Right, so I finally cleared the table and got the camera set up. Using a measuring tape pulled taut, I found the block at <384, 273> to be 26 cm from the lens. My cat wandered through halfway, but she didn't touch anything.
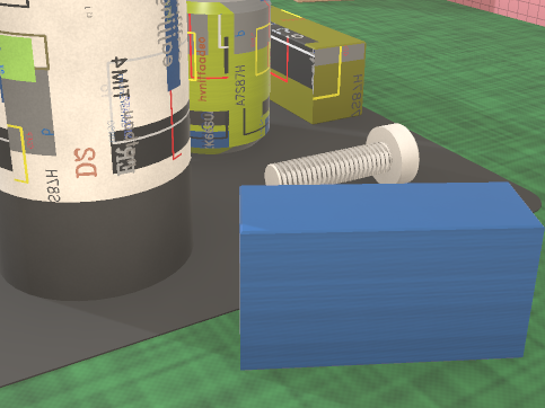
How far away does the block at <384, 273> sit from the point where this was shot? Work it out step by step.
Distance from the camera ≈ 26.0 cm (from the question)
There's nothing to calculate: the depth is 26.0 cm.
